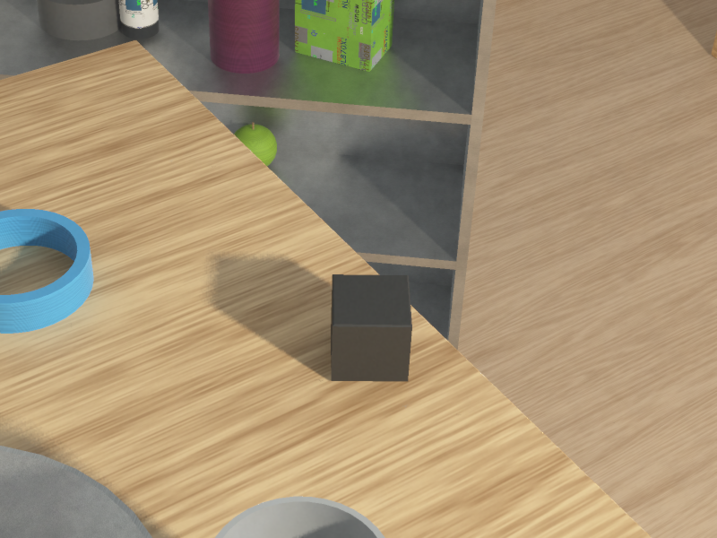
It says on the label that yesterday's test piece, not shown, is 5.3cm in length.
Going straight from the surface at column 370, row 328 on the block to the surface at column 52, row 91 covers 38.5cm.
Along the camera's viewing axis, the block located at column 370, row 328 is 75.6cm out.
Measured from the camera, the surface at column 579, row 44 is 249.8cm away.
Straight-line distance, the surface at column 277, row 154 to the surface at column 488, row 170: 49.4cm.
